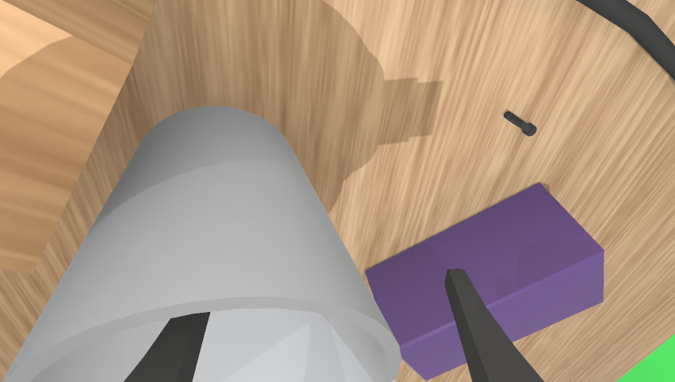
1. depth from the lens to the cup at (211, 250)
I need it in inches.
2.6
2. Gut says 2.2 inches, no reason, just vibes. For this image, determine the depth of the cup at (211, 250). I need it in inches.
2.6
